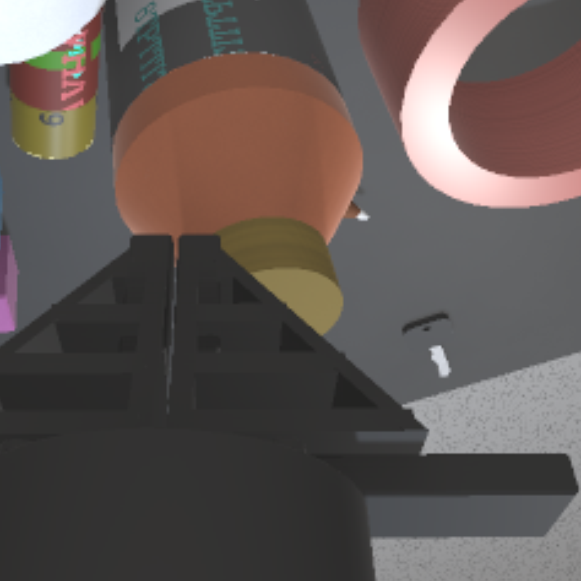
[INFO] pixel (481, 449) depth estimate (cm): 272
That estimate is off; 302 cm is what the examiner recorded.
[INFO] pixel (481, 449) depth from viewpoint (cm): 302
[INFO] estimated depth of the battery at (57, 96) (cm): 25
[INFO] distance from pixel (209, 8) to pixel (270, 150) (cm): 5
